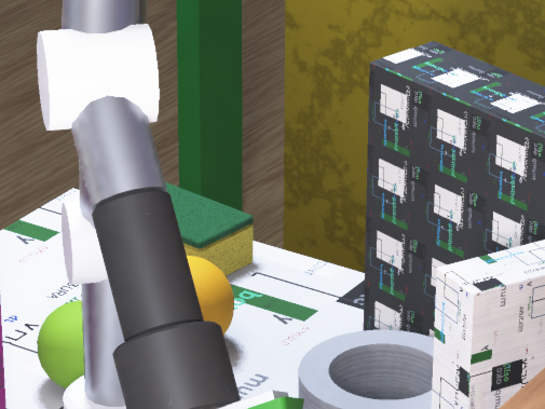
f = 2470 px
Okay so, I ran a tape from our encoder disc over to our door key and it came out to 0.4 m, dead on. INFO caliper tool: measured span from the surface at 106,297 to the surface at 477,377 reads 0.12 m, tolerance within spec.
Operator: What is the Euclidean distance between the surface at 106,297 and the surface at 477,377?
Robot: 0.12 m
